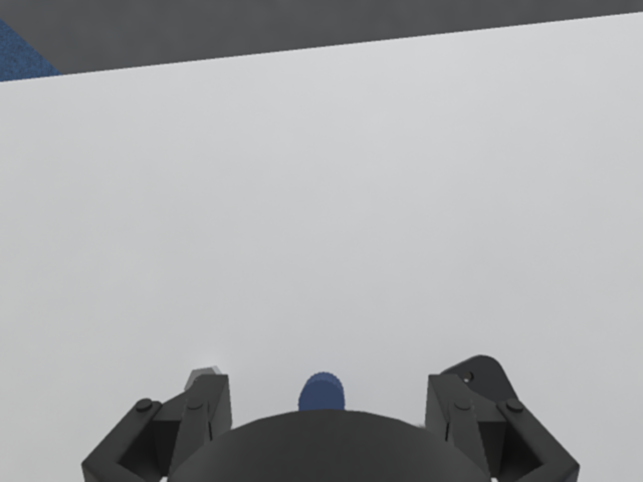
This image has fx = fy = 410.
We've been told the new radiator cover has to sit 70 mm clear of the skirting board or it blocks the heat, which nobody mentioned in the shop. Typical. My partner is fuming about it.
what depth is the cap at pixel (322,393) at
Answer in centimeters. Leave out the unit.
13.4
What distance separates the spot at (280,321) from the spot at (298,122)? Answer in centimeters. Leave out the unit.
8.6
